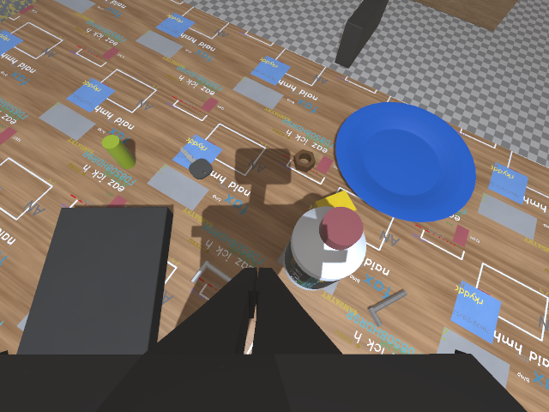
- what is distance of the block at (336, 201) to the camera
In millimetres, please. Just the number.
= 327
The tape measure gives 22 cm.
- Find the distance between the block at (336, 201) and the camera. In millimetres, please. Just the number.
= 220
